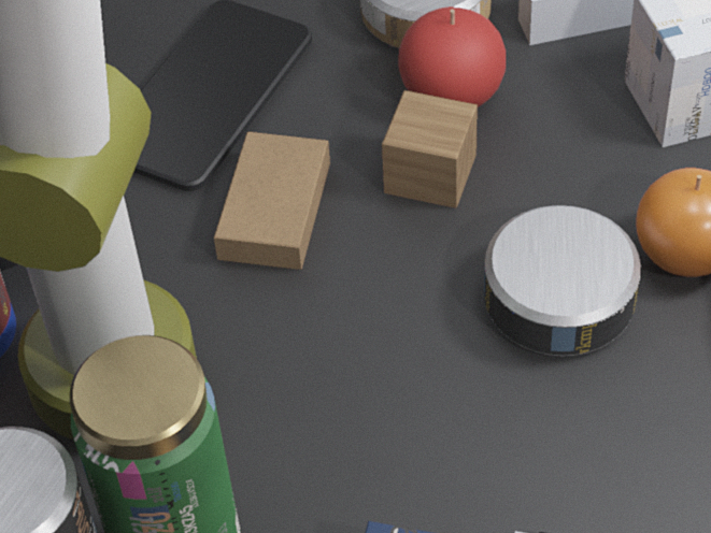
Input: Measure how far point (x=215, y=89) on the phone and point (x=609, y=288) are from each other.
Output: 29.3 cm
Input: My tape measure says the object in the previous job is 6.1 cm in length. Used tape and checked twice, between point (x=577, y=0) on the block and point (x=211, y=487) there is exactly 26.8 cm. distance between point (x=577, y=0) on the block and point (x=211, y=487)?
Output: 26.8 cm
